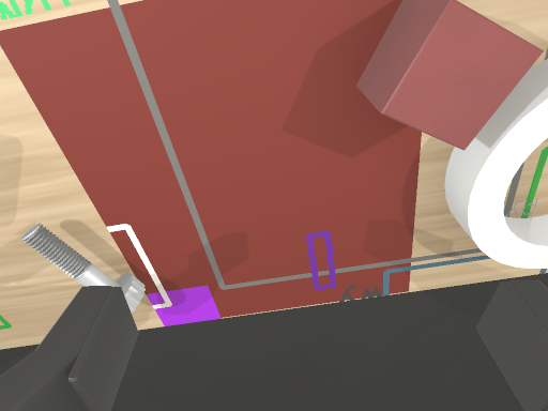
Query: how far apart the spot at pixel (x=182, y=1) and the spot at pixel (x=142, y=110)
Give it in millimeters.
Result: 48 millimeters.
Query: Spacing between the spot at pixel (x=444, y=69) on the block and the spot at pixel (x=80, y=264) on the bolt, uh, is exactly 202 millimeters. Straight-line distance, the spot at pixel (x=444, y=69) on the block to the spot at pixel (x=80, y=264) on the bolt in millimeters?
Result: 202 millimeters.
